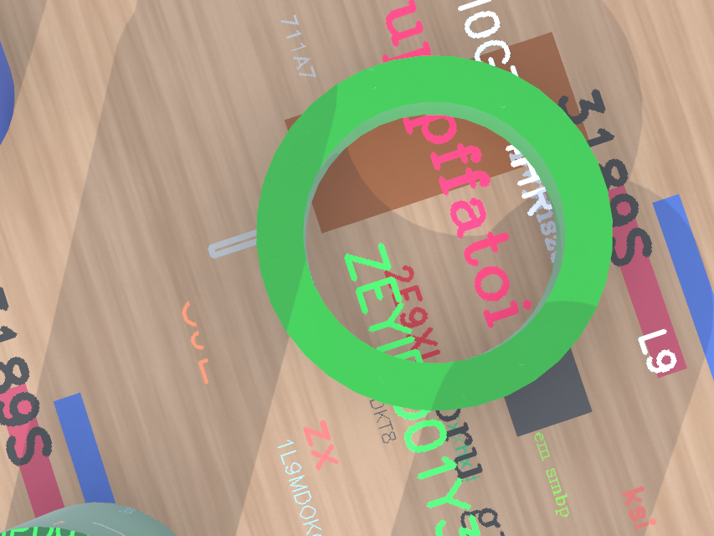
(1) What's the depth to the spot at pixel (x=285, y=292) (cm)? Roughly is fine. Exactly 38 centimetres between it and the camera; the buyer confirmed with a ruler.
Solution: 38 centimetres
